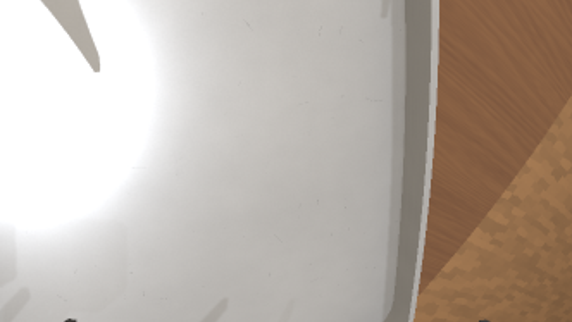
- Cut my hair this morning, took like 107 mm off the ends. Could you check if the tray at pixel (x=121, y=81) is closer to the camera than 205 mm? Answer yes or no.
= Yes.
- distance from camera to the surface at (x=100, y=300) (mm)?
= 209
